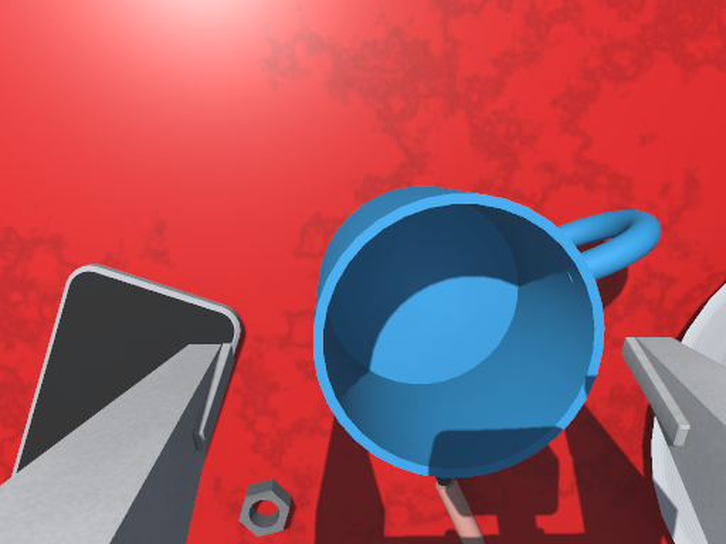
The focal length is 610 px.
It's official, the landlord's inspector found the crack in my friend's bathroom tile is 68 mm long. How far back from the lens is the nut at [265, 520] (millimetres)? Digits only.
267
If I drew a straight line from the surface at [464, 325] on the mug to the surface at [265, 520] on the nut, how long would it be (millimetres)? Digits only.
121
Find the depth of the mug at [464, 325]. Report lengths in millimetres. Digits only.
258
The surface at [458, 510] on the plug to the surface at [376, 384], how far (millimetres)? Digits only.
72
